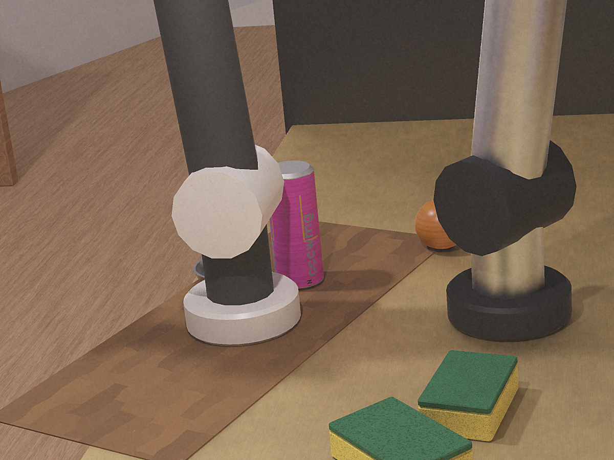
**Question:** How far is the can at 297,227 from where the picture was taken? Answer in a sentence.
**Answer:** Seen from the camera, the can at 297,227 lies at a depth of 1375 mm.

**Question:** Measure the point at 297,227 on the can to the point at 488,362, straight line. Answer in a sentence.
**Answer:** The 3D distance between the point at 297,227 on the can and the point at 488,362 comes to 312 mm.

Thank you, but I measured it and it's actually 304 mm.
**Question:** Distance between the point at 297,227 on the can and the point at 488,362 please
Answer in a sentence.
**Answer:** Measured point to point, the point at 297,227 on the can and the point at 488,362 are 304 mm apart.

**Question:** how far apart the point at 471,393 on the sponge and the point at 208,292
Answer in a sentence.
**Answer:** The 3D distance between the point at 471,393 on the sponge and the point at 208,292 comes to 325 mm.

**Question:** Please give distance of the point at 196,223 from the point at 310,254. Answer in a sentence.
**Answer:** The vector from the point at 196,223 to the point at 310,254 has a length of 173 mm.

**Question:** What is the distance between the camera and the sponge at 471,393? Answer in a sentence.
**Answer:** The sponge at 471,393 has a depth from the camera of 1063 mm.

